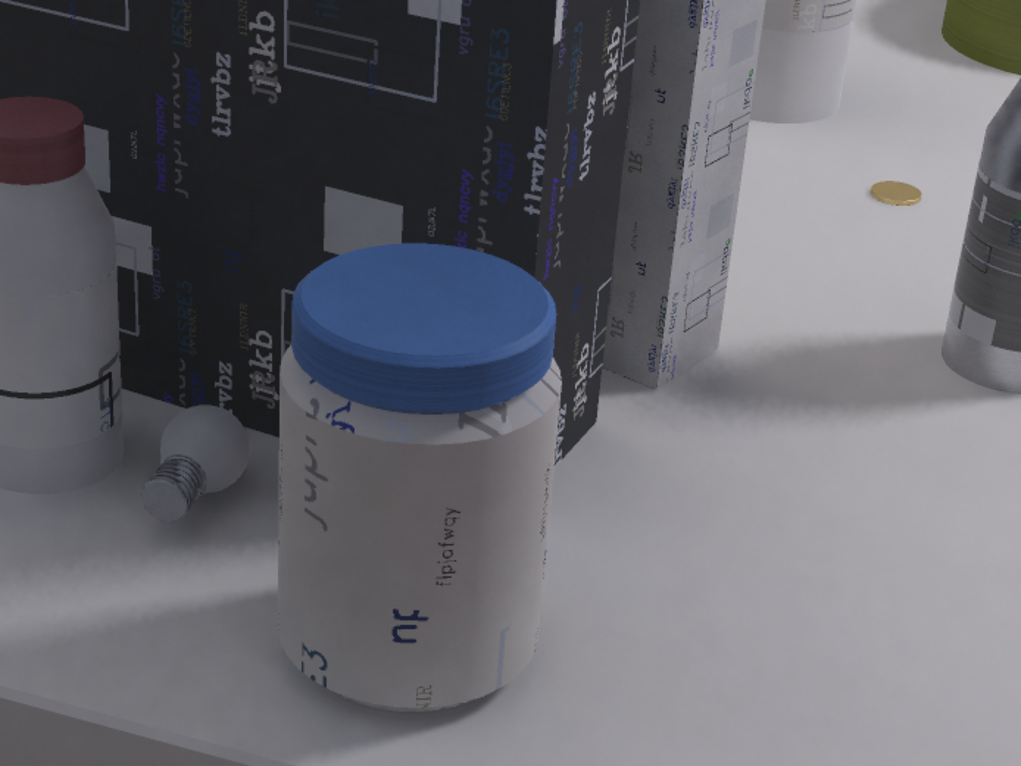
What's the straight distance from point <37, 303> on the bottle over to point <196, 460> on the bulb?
61mm
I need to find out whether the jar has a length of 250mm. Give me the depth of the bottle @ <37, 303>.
533mm
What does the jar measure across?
64mm
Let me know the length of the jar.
113mm
